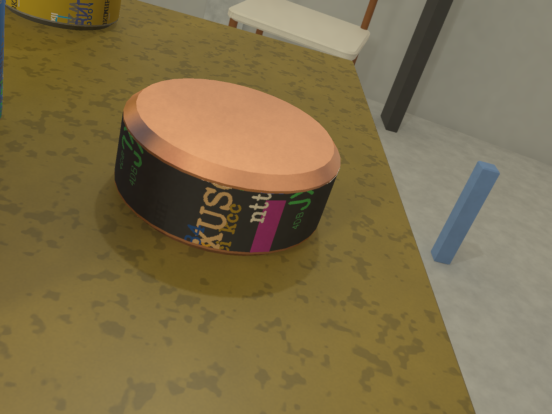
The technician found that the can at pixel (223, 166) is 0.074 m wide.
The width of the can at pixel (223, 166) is 0.074 m.
